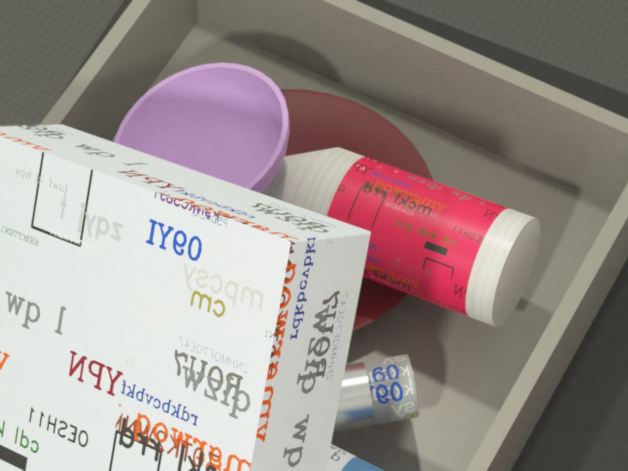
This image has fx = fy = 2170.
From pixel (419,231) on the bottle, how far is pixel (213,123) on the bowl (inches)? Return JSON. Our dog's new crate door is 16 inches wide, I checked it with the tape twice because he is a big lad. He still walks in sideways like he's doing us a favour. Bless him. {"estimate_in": 5.5}
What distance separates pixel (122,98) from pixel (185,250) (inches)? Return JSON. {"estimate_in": 11.2}
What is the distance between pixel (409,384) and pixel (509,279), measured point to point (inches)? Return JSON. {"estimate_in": 3}
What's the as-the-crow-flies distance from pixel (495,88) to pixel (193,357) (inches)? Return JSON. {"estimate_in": 12}
